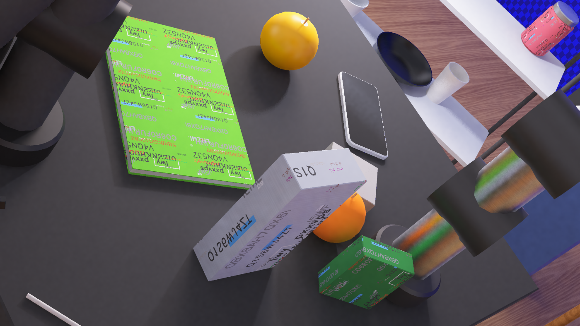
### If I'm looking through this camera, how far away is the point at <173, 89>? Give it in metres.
1.022

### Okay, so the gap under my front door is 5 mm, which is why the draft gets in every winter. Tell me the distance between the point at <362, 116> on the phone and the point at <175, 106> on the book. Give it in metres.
0.326

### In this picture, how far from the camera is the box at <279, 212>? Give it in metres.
0.805

